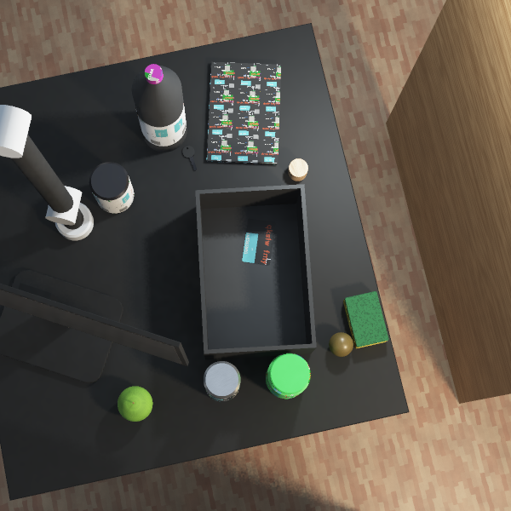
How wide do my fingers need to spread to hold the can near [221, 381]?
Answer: About 0.06 metres.
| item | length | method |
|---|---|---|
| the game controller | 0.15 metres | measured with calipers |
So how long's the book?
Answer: About 0.2 metres.
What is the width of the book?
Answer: About 0.14 metres.
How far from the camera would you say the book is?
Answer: About 1.96 metres.
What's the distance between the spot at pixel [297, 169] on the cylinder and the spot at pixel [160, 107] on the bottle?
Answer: About 0.33 metres.
